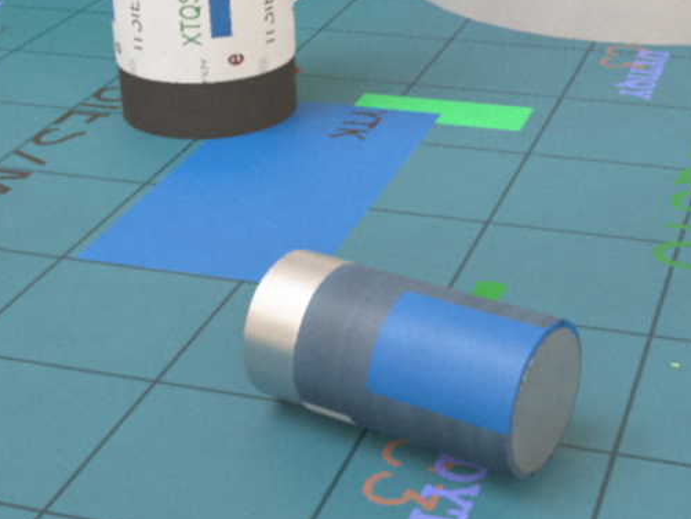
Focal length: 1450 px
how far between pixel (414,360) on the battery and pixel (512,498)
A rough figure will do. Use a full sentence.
The vector from pixel (414,360) on the battery to pixel (512,498) has a length of 3 cm.

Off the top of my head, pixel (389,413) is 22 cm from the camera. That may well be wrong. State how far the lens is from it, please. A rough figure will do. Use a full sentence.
Along the camera's viewing axis, pixel (389,413) is 23 cm out.

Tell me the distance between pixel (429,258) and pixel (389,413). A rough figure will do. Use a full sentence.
The vector from pixel (429,258) to pixel (389,413) has a length of 8 cm.

